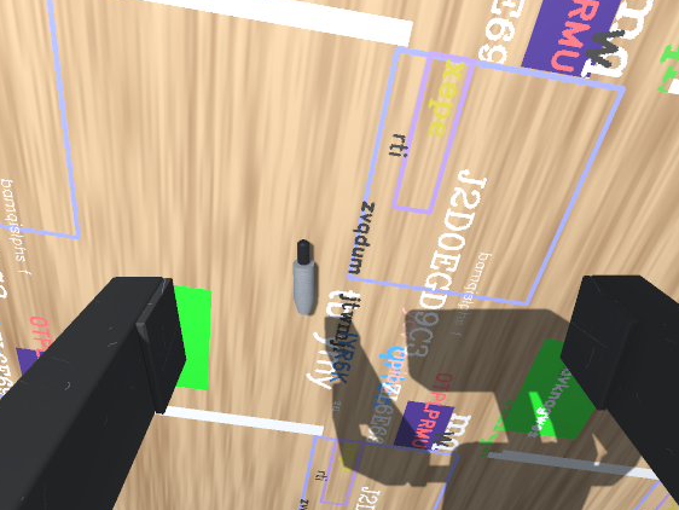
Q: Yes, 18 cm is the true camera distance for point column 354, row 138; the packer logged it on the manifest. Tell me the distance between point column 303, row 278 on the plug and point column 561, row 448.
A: I get 19.2 cm.
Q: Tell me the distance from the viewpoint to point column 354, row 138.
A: The camera is 18 cm from point column 354, row 138.
